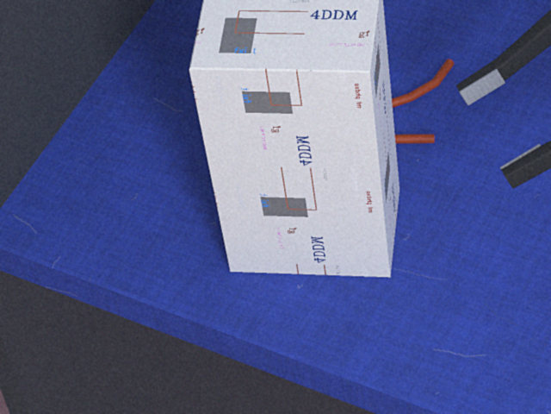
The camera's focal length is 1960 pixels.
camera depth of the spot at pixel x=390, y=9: 1.318m
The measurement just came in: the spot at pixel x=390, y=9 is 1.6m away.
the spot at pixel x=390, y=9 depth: 1.6m
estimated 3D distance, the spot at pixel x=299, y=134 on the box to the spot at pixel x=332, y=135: 0.023m
